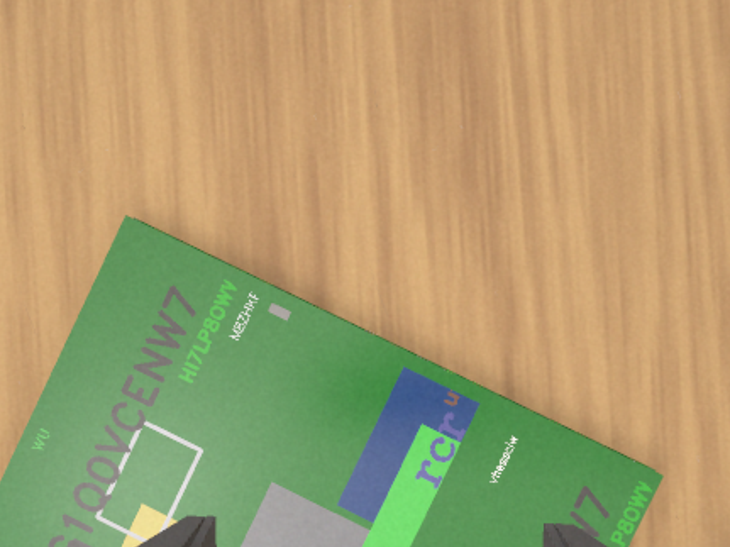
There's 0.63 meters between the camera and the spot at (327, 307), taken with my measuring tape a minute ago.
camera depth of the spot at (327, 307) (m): 0.63
